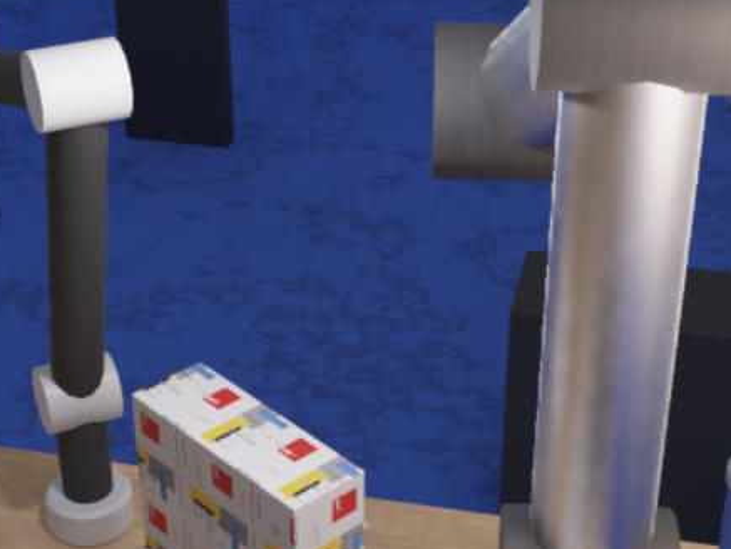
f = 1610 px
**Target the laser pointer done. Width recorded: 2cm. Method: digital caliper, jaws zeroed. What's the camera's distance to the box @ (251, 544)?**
106cm.

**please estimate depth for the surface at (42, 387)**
124cm.

